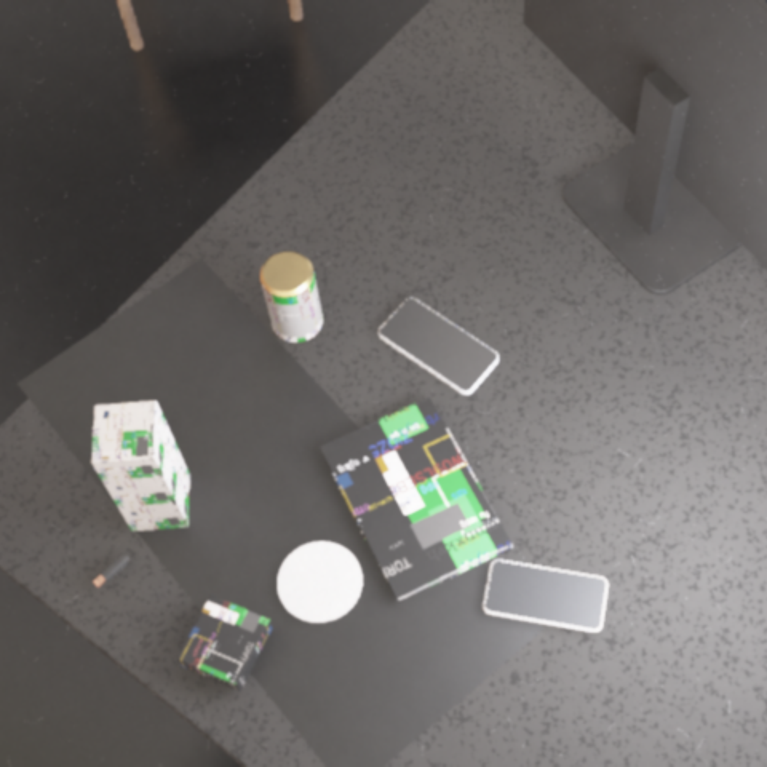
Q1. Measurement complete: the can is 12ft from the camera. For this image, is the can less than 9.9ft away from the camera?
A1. no

